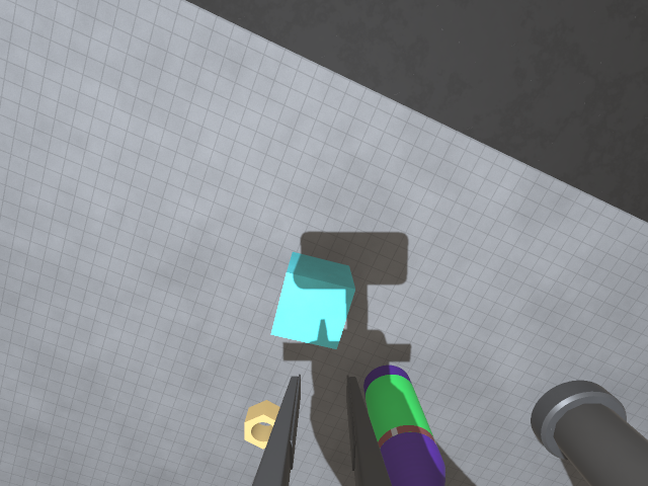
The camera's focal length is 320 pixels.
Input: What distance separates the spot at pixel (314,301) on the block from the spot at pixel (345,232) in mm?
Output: 76 mm
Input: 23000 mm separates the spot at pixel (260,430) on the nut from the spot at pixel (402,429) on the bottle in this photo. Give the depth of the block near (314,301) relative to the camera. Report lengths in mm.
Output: 250 mm
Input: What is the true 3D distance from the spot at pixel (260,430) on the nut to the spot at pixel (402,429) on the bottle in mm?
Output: That 23000 mm doesn't fit this picture. I'd estimate 167 mm.
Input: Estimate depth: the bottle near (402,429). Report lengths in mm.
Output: 253 mm
